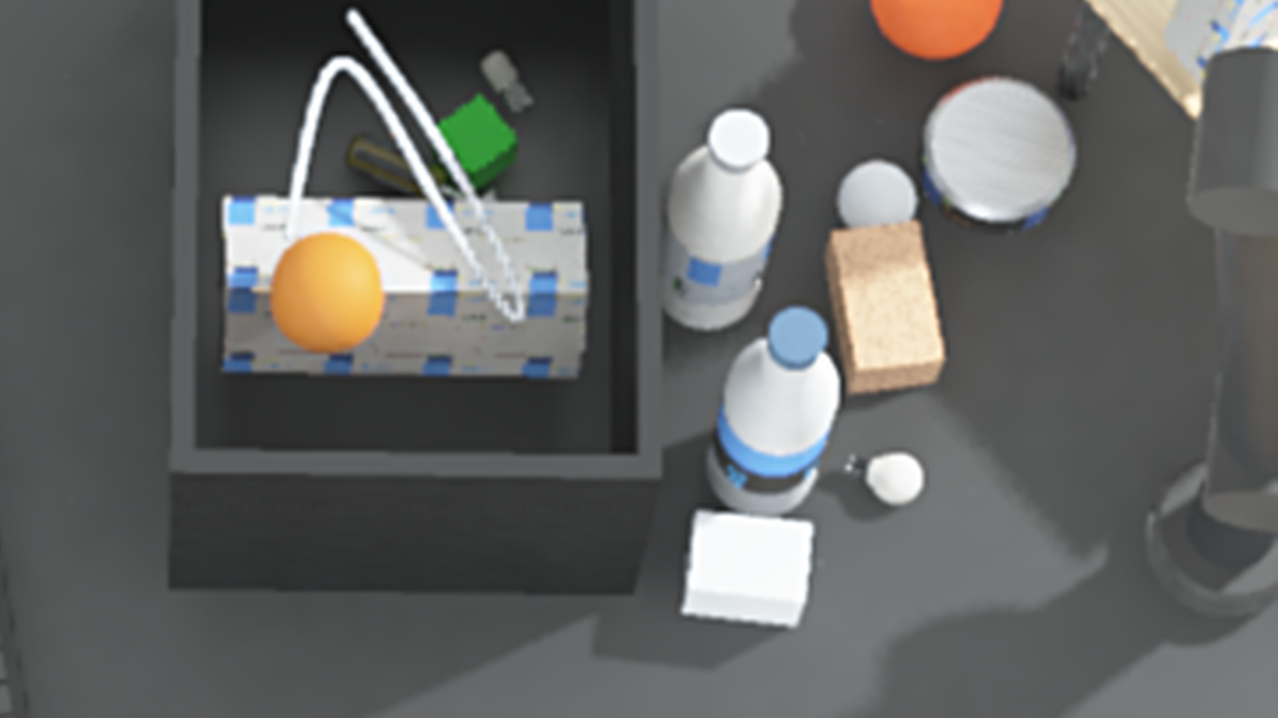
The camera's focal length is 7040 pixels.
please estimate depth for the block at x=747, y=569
~388 centimetres
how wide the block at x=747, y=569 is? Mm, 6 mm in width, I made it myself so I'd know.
6 mm can't be right. It looks like about 6 centimetres.
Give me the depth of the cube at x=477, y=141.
~397 centimetres
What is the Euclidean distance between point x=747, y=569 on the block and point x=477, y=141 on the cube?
~29 centimetres
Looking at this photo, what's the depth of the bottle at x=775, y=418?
~380 centimetres
